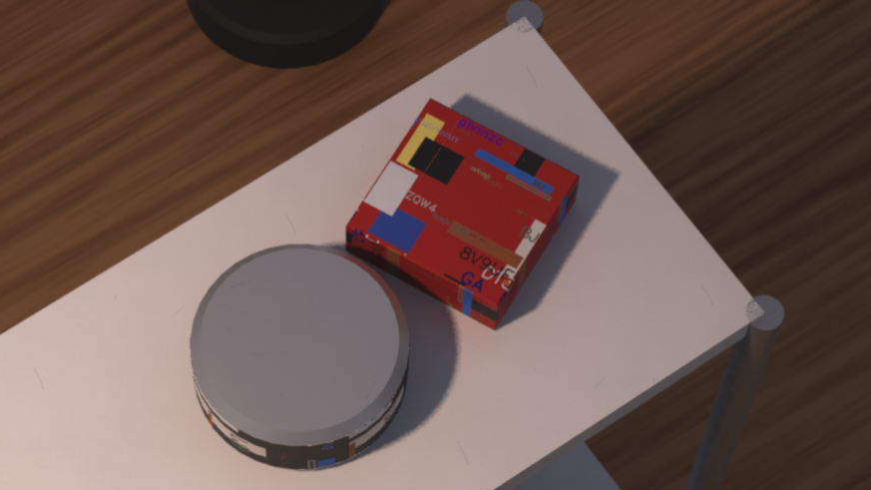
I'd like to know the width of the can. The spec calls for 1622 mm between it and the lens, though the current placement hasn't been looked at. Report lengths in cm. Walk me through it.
Distance from the camera ≈ 105.5 cm
Opposite edges: (191, 356), (408, 356)
Size in pixels = 408 − 191 = 217 px
Focal length ≈ 2730 px
Actual size = distance from the camera × size in pixels ÷ focal length = 105.5 × 217 ÷ 2730 = 8.4 cm
